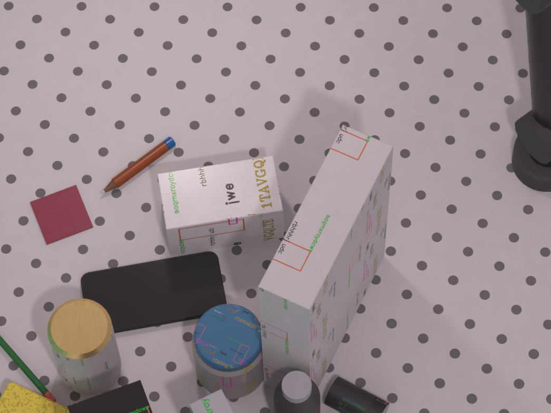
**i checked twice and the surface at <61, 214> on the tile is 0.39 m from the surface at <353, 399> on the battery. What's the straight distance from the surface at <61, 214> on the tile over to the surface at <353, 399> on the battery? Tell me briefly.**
0.39 m

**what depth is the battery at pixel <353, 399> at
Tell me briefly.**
2.18 m.

